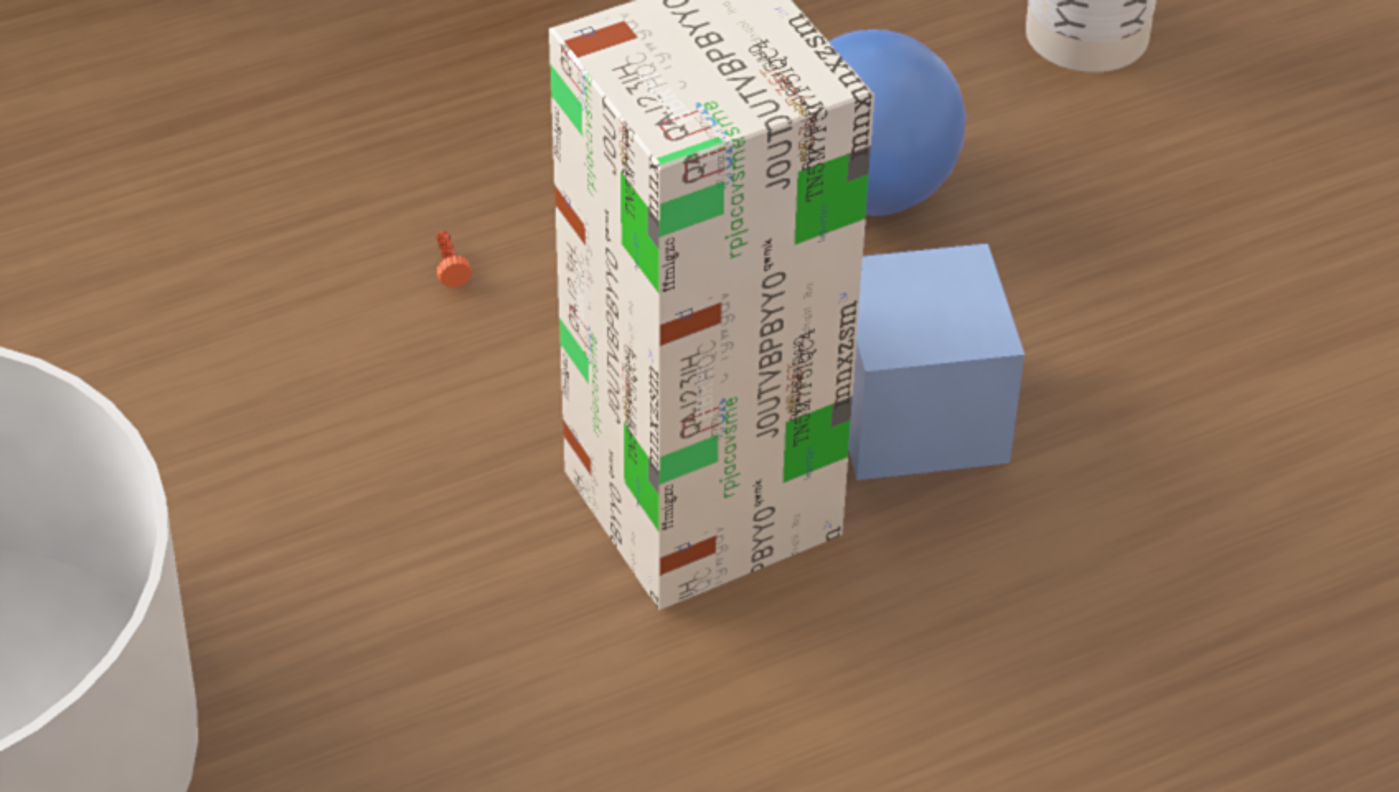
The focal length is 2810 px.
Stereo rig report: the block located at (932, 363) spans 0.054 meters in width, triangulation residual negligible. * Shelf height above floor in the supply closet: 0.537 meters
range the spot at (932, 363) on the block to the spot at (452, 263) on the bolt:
0.186 meters
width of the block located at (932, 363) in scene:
0.054 meters
